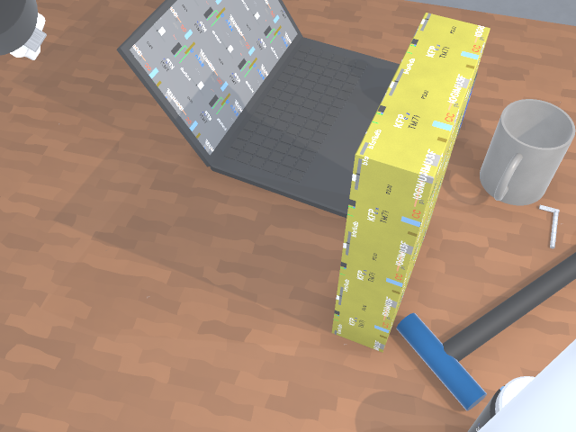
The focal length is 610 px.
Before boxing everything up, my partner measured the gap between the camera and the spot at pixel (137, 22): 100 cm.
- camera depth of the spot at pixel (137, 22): 100 cm
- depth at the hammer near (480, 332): 63.9 cm
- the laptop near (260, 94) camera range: 87.8 cm
